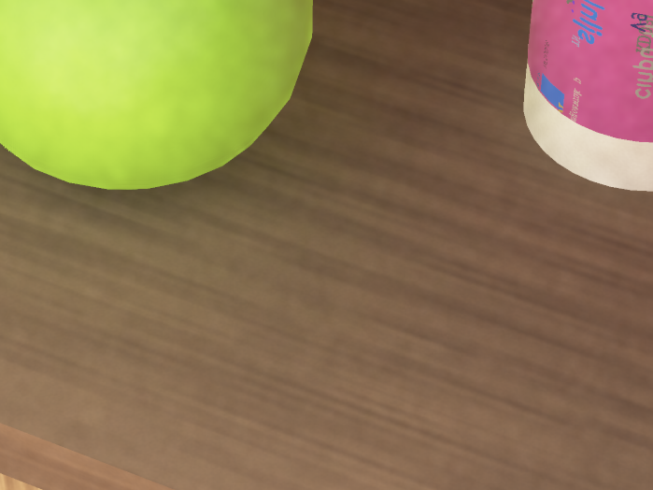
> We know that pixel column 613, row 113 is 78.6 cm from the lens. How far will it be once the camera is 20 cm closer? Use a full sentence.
That would be 58.6 cm.
